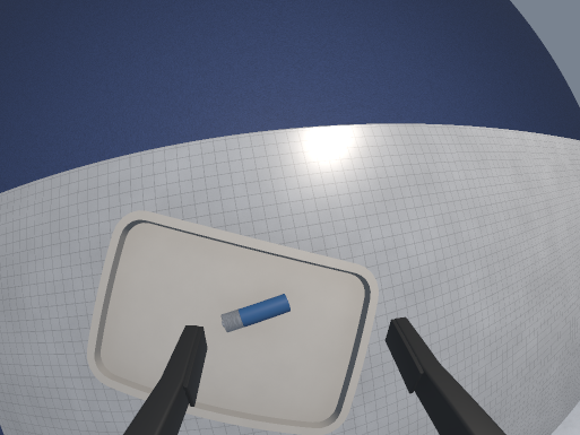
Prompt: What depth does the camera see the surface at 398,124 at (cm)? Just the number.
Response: 27.5

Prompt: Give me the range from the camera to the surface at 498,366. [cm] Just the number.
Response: 23.5

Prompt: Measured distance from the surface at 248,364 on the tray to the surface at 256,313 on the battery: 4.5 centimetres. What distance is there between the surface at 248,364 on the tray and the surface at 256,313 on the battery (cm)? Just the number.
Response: 4.5

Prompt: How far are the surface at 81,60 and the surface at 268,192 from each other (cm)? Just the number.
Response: 170.8

